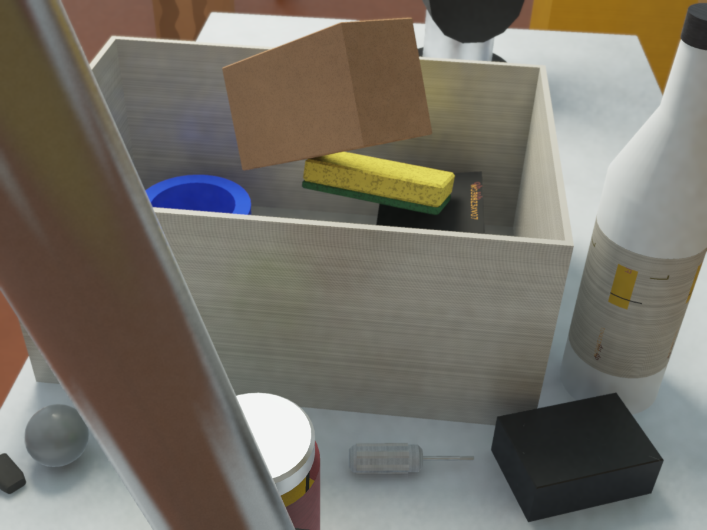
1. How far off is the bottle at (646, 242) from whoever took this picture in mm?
~566 mm
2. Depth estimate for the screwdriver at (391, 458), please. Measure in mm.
~602 mm
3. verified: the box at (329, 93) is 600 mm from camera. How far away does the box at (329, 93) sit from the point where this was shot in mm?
600 mm
